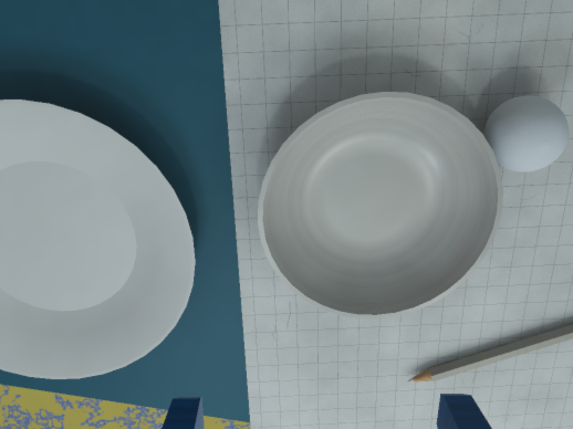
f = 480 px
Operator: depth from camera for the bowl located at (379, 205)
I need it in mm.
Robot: 306 mm from the camera.
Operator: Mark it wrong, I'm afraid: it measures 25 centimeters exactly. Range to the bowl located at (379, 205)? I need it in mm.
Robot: The depth is 250 mm.
